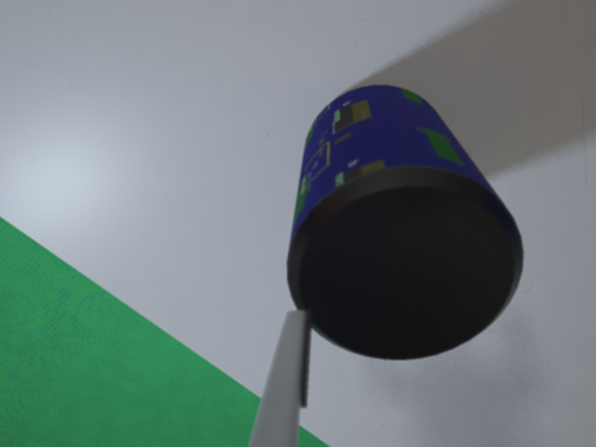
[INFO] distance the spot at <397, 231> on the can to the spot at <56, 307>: 1237 millimetres.
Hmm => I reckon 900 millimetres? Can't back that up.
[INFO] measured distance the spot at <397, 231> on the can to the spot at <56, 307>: 1237 millimetres.
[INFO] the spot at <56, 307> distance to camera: 1169 millimetres.
